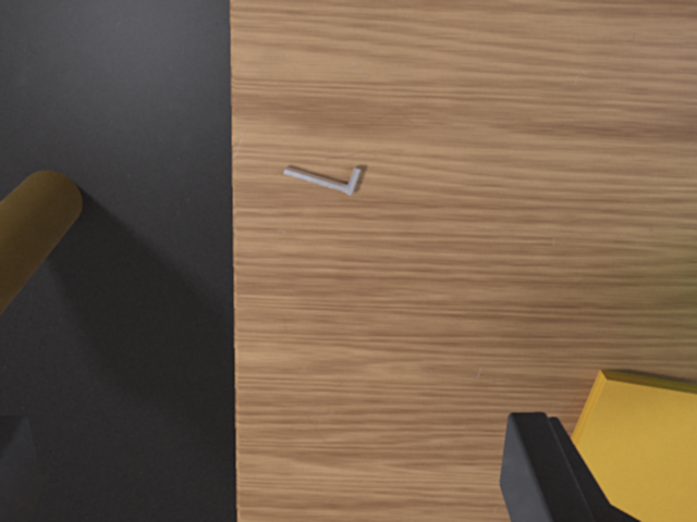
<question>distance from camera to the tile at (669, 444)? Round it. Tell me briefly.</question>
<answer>The camera depth at the tile at (669, 444) is 42 centimeters.</answer>
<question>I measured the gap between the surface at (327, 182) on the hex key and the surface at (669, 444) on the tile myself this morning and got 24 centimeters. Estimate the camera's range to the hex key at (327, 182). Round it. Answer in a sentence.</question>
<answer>The hex key at (327, 182) has a depth from the camera of 34 centimeters.</answer>
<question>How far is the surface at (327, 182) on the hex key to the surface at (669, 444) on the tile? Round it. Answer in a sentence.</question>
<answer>The 3D distance between the surface at (327, 182) on the hex key and the surface at (669, 444) on the tile comes to 24 centimeters.</answer>
